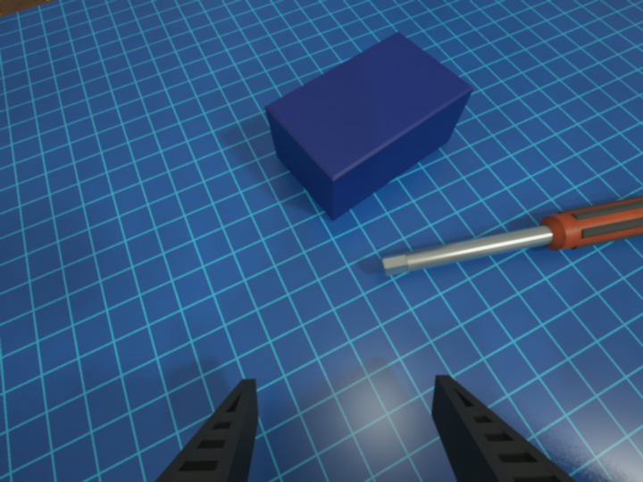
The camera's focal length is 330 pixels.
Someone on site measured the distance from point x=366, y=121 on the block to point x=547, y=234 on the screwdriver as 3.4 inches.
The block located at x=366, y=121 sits 5.1 inches from the camera.
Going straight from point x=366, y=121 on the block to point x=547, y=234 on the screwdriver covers 3.4 inches.
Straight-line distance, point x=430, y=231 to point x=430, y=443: 3.3 inches.
